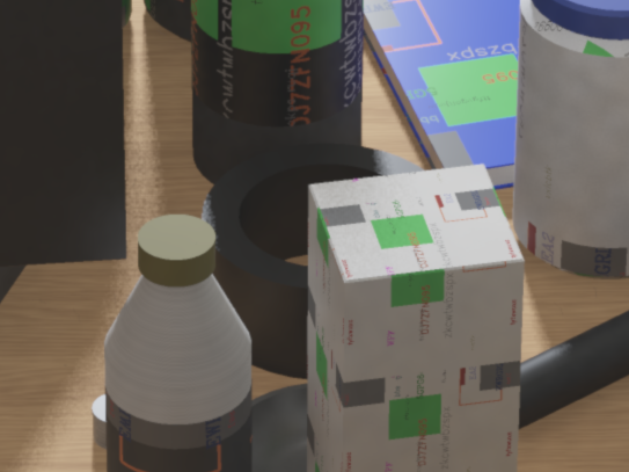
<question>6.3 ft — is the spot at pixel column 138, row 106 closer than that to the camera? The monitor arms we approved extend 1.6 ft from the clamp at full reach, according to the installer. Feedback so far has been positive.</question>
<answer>No.</answer>
